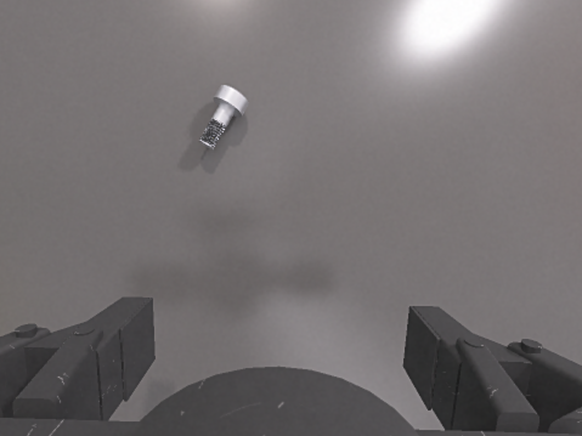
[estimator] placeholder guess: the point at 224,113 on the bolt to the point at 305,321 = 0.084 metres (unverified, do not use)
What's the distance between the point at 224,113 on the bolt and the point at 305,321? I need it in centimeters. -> 10.9
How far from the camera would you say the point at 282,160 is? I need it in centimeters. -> 16.5
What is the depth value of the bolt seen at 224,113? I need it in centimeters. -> 14.9
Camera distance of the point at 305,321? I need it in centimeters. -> 16.7
